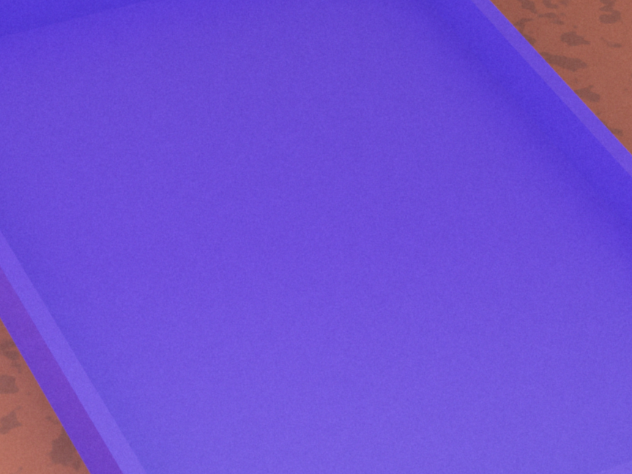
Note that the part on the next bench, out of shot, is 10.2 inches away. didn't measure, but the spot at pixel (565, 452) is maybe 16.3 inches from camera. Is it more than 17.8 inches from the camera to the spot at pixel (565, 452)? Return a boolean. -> true
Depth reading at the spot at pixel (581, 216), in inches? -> Roughly 24.2 inches from the viewpoint.
